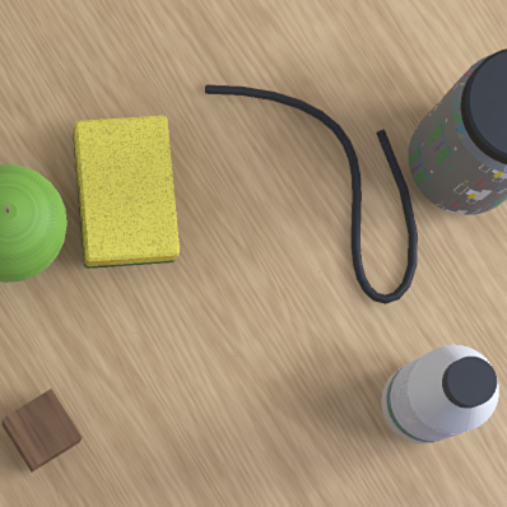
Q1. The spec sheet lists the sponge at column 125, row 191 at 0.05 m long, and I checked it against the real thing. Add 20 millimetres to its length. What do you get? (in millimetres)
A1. 70 millimetres

